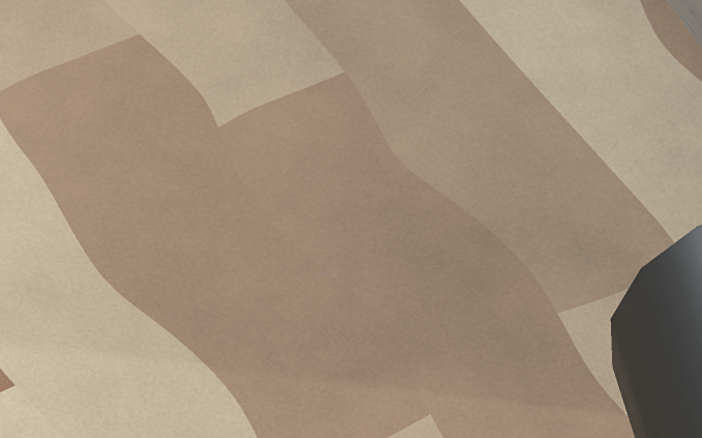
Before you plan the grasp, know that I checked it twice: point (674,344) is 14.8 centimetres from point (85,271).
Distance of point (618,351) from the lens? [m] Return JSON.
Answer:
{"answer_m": 0.645}
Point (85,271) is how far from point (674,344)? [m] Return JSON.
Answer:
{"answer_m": 0.148}
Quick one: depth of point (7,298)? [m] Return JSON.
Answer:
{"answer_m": 0.749}
